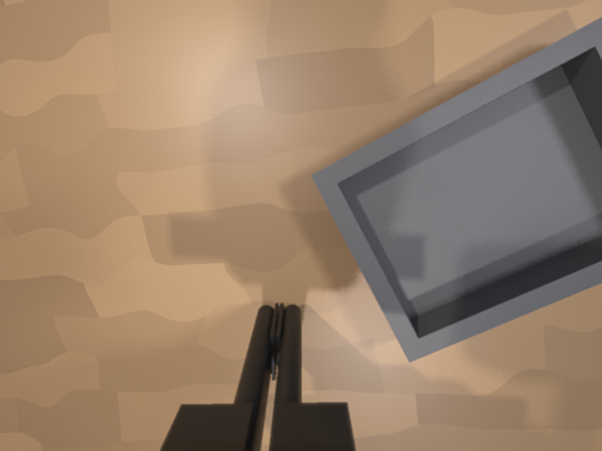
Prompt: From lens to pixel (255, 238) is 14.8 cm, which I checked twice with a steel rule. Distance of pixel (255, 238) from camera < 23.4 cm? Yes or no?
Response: Yes.

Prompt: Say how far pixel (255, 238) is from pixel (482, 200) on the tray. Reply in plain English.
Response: I get 8.8 cm.

